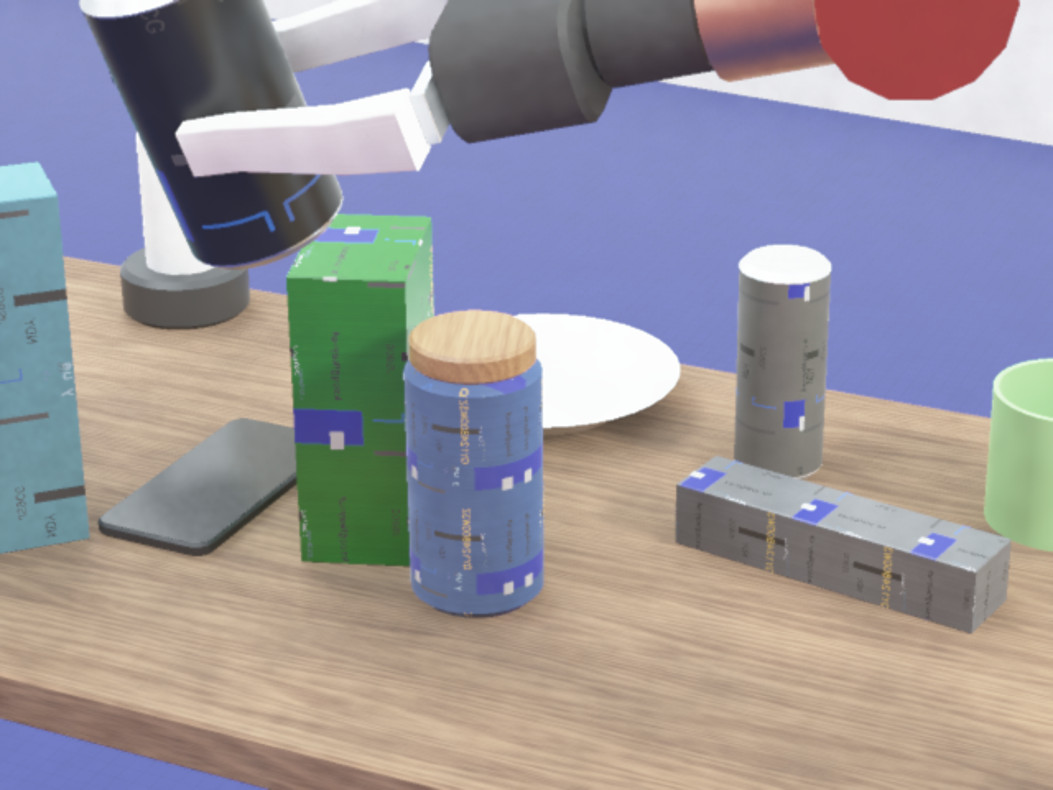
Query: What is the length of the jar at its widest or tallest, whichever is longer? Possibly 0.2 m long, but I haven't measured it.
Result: 0.16 m
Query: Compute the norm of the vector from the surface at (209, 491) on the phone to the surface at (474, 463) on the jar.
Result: 0.23 m
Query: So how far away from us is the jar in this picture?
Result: 1.28 m
